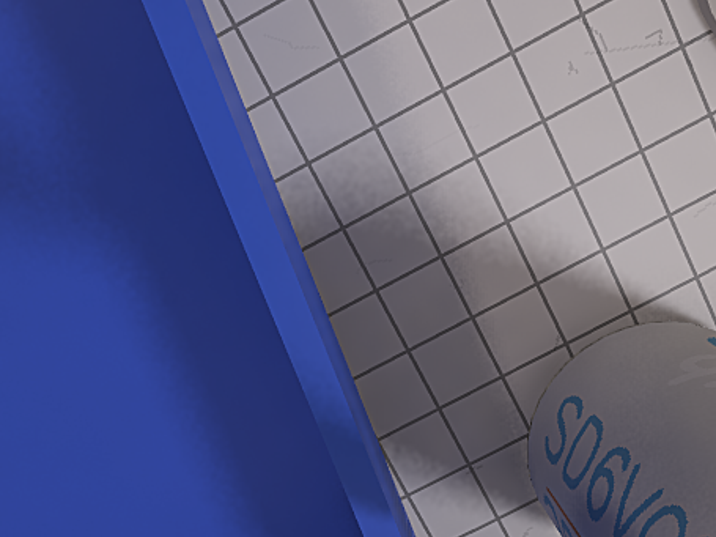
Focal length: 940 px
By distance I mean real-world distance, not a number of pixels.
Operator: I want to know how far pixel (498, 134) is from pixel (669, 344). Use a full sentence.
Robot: Measured point to point, pixel (498, 134) and pixel (669, 344) are 51 mm apart.
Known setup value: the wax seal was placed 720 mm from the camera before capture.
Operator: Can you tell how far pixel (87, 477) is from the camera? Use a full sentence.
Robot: Seen from the camera, pixel (87, 477) lies at a depth of 191 mm.
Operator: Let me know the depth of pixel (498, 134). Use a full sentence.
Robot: Pixel (498, 134) has a depth from the camera of 187 mm.
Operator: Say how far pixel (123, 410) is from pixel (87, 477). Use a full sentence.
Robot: From pixel (123, 410) to pixel (87, 477) it is 17 mm.
